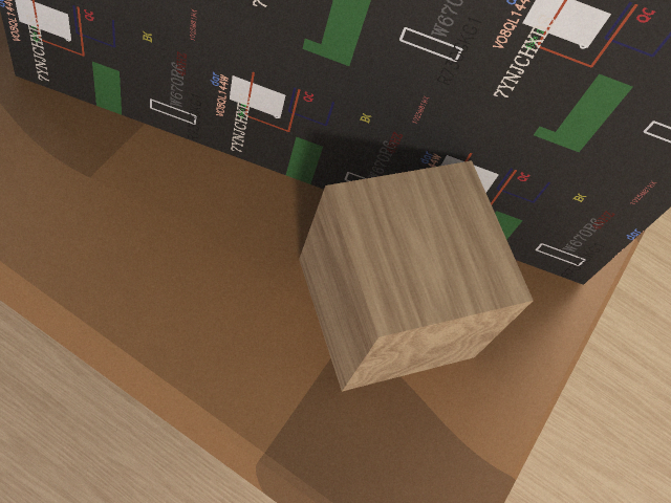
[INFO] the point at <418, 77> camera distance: 191 millimetres.
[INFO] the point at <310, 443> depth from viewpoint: 208 millimetres.
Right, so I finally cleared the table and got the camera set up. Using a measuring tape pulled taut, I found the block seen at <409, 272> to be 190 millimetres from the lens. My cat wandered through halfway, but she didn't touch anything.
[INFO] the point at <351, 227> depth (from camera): 192 millimetres.
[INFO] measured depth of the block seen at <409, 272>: 190 millimetres.
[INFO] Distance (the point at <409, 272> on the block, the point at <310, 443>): 54 millimetres.
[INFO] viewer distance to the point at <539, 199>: 218 millimetres.
